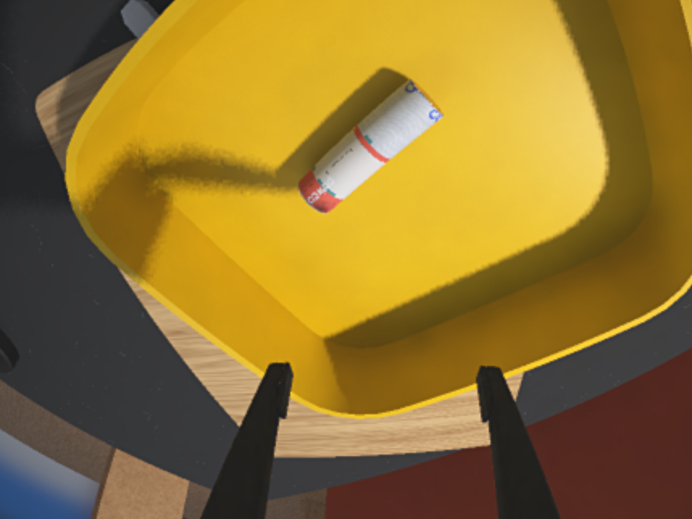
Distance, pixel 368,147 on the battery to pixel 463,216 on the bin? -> 0.07 meters or so.
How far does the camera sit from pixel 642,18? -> That's 0.1 meters.
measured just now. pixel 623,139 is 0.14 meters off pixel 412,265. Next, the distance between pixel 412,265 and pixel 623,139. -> Straight line: 0.14 meters.
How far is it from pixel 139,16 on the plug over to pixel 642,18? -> Straight line: 0.21 meters.
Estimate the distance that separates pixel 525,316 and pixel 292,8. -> It comes to 0.21 meters.
